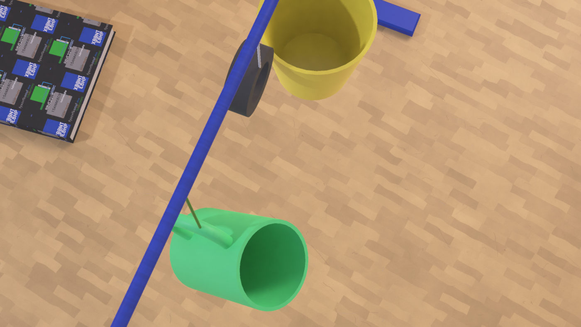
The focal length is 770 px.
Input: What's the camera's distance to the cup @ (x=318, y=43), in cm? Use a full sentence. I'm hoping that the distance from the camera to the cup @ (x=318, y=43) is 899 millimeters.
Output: The depth of the cup @ (x=318, y=43) is 66.2 cm.
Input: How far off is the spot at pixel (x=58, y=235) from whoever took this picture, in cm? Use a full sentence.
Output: Along the camera's viewing axis, the spot at pixel (x=58, y=235) is 90.2 cm out.
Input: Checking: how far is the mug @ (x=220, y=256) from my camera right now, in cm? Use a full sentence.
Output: The mug @ (x=220, y=256) is at a depth of 55.6 cm.
